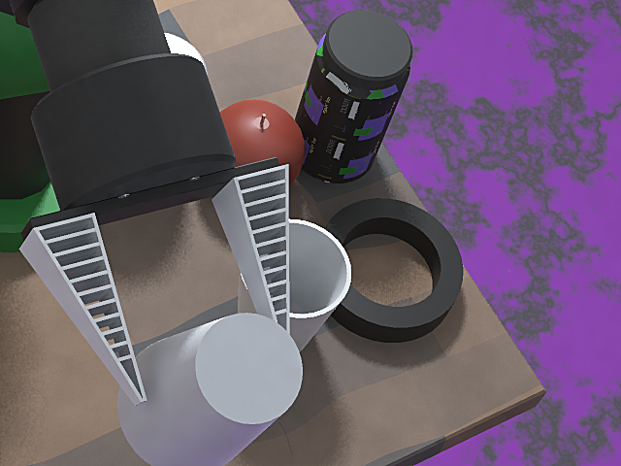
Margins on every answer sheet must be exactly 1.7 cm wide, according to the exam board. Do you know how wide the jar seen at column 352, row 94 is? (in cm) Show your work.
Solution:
Depth ≈ 108.8 cm
Edges: (307, 82), (394, 111)
Apparent size = √((394 - 307)² + (111 - 82)²) = 92 px
Focal length ≈ 1500 px
True size = depth × apparent size / focal length = 108.8 × 92 / 1500 = 6.7 cm
